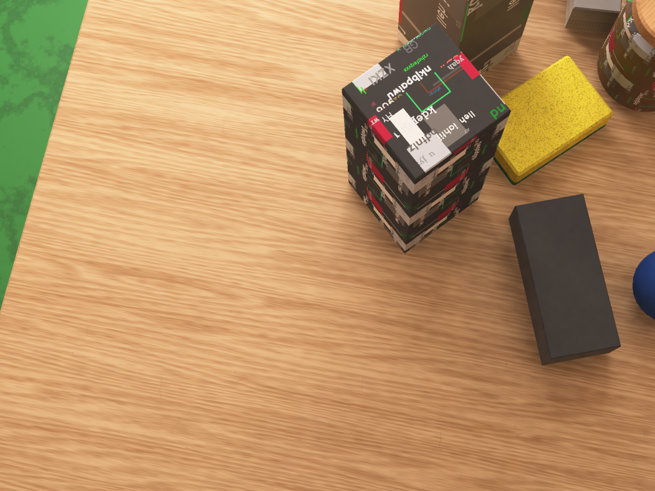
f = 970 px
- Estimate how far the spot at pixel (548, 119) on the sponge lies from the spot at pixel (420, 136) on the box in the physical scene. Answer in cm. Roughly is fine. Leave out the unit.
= 21
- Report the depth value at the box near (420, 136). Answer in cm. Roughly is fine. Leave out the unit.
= 58
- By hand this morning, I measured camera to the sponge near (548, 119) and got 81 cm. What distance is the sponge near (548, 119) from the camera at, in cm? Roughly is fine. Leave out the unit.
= 81
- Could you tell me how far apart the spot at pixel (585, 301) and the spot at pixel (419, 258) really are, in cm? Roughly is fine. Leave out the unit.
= 14
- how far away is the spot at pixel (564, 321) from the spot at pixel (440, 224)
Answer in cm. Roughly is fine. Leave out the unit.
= 13
